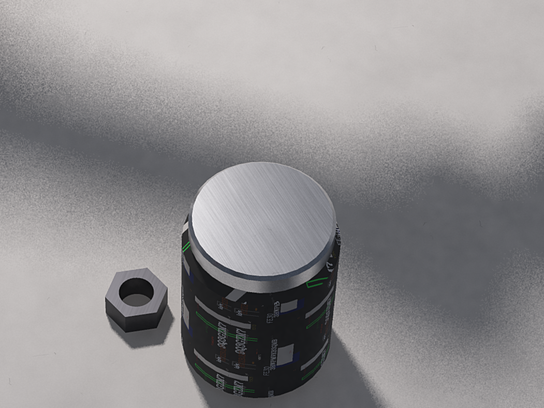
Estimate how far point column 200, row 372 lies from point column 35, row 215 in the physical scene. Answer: 155 mm
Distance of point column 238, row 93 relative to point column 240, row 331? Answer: 239 mm
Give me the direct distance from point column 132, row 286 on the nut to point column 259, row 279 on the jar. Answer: 149 mm
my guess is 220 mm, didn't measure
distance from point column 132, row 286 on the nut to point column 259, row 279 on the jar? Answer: 149 mm
